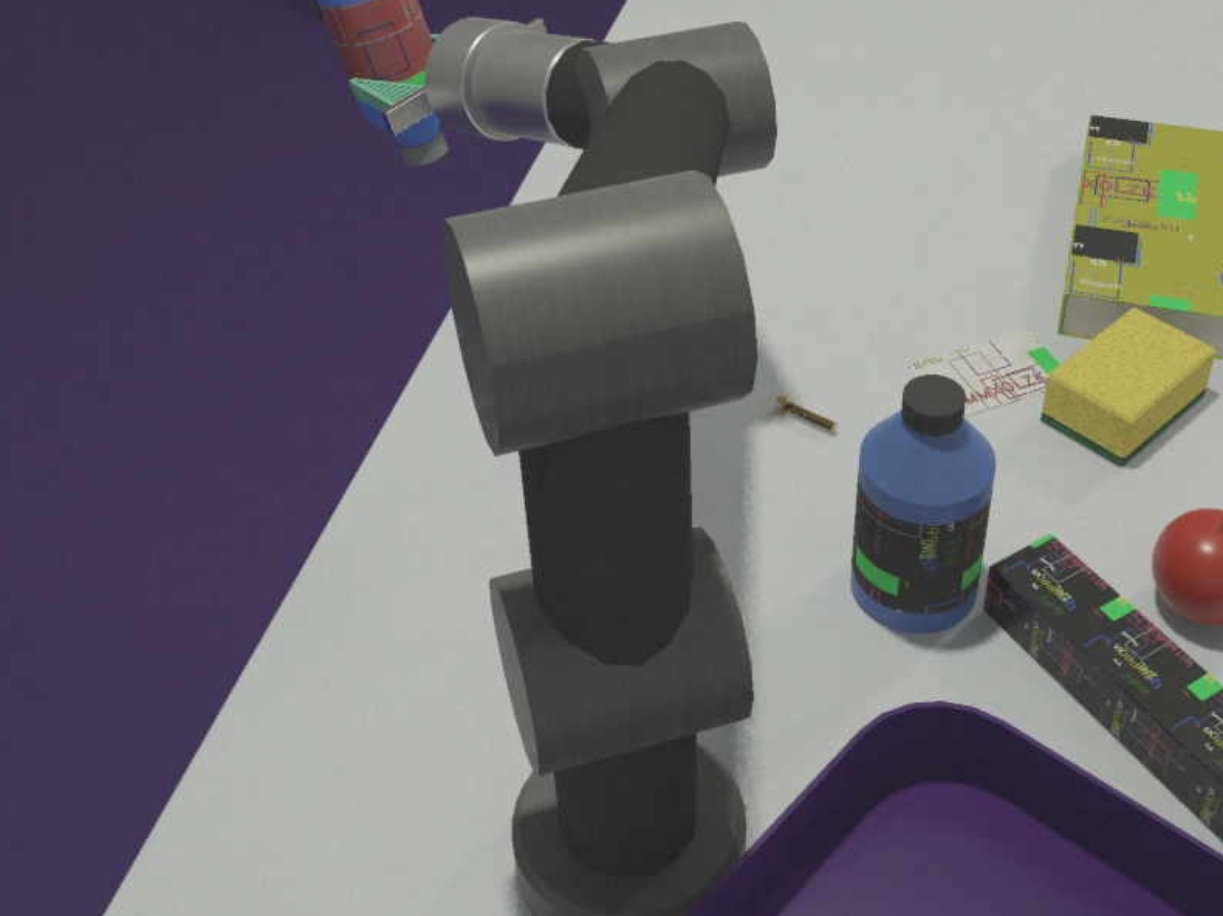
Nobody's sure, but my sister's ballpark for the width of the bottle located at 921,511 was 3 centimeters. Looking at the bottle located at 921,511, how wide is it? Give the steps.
Depth ≈ 80.9 cm
Edge pixels: (857, 498), (988, 509)
Span in pixels = √((988 - 857)² + (509 - 498)²) = 131 px
Focal length ≈ 1650 px
Real span = depth · span in pixels / focal length = 80.9 · 131 / 1650 = 6.4 cm
